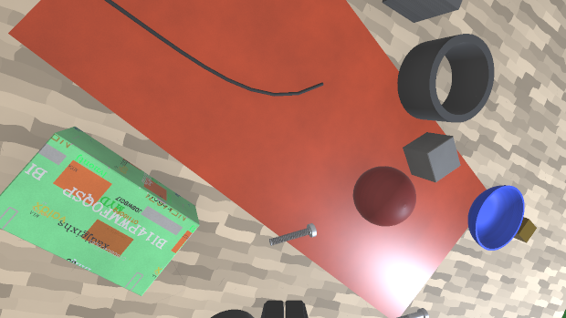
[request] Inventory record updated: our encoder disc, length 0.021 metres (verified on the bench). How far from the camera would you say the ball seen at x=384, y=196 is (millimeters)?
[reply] The depth is 306 millimeters.
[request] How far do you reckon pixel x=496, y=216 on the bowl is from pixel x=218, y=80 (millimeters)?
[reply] Estimated: 446 millimeters.
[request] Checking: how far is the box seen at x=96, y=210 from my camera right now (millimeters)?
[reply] Around 226 millimeters.
